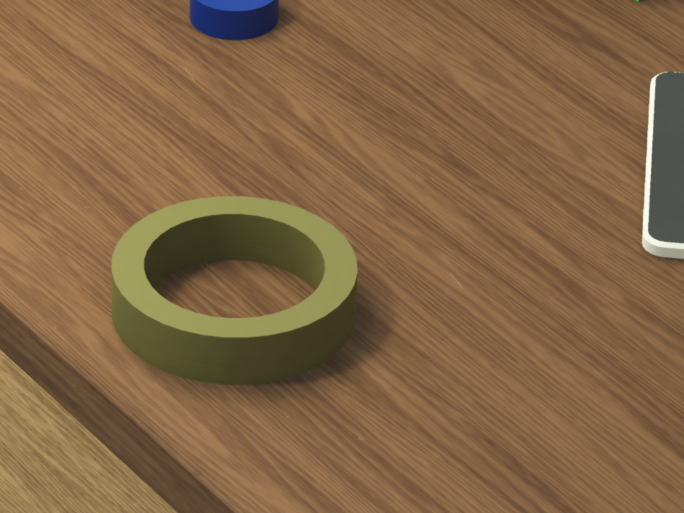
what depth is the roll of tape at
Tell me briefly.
Roughly 1.49 meters from the viewpoint.
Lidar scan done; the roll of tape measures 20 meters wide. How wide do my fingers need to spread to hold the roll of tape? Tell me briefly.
About 0.1 meters, going by the photo. Is 20 meters a typo?
